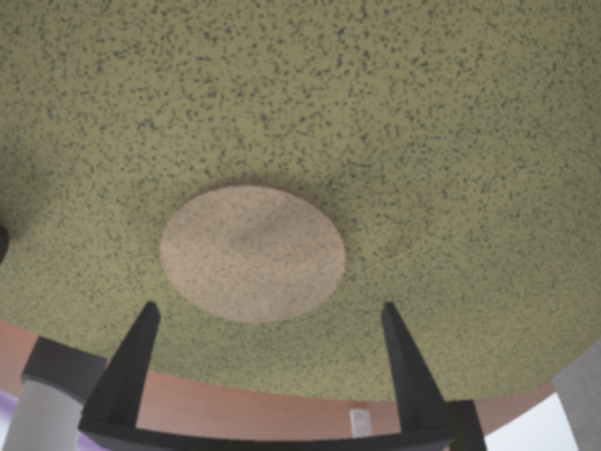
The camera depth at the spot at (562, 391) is 36.3 centimetres.
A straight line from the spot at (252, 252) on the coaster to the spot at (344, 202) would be 4.9 centimetres long.
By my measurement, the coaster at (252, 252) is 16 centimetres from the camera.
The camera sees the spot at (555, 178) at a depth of 14.4 centimetres.
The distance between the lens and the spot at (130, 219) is 15 centimetres.
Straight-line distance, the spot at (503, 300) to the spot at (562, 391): 38 centimetres.
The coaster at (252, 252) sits 16 centimetres from the camera.
